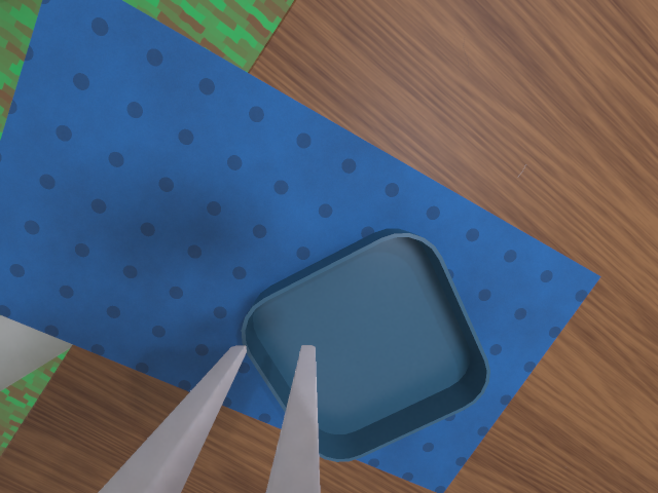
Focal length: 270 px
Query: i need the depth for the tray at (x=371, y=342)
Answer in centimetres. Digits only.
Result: 19.9
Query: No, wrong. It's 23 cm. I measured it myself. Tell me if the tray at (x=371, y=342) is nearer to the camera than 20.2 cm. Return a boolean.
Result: false
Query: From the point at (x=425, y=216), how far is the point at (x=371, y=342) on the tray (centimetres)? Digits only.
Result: 11.6
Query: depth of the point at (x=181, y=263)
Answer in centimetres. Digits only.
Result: 21.4
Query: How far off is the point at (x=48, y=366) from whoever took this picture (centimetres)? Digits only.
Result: 127
